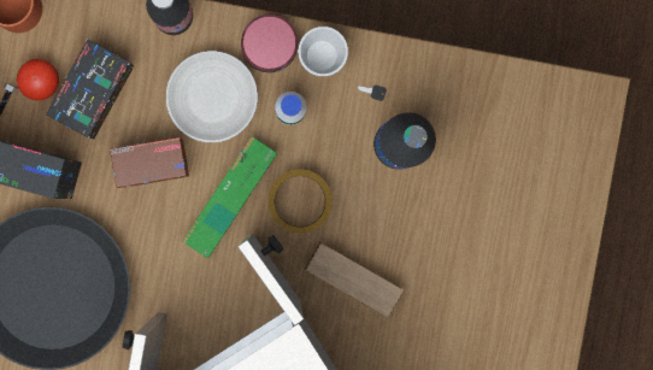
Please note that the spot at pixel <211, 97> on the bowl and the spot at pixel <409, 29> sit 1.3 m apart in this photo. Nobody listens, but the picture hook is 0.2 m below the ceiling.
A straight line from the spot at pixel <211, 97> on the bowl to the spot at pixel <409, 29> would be 1.3 m long.
